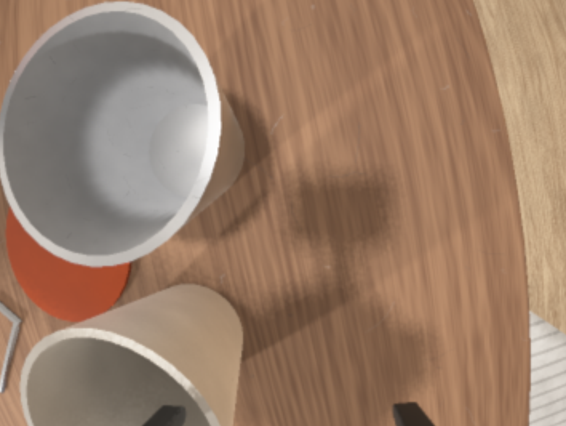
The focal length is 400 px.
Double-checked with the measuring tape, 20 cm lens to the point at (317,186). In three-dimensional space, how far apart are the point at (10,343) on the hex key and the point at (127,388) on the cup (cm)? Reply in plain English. It comes to 11.7 centimeters.
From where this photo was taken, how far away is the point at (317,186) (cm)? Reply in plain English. You said it's 20 centimeters.
